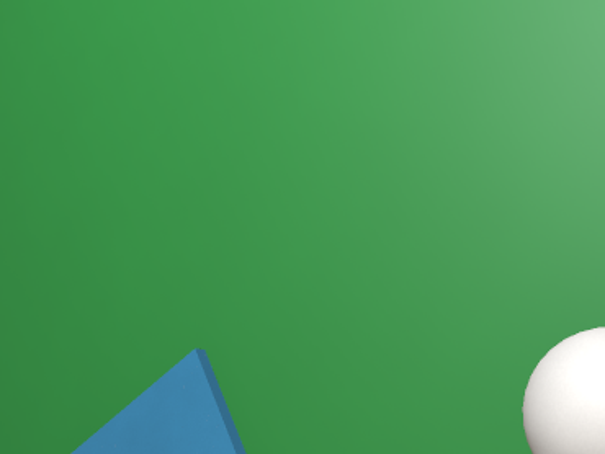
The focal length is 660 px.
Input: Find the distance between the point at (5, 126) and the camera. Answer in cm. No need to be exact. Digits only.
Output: 46
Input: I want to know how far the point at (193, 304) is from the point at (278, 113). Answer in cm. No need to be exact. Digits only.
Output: 10
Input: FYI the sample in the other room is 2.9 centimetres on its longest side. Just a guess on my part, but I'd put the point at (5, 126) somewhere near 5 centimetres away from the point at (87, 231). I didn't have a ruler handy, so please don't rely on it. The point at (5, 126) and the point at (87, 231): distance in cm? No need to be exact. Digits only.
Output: 13
